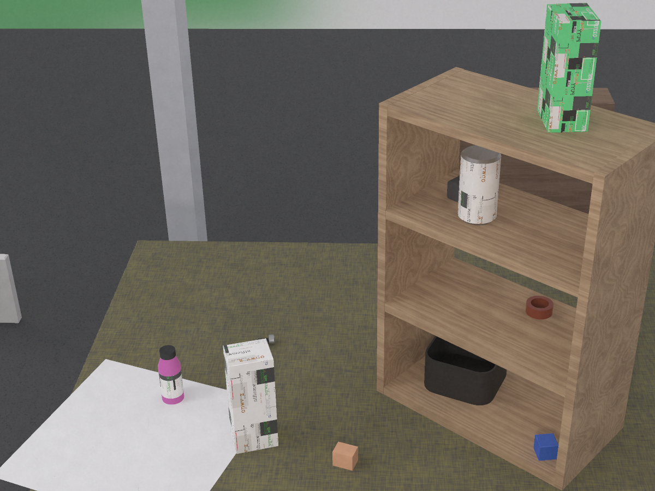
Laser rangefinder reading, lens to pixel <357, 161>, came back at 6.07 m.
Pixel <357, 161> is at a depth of 6.07 m.
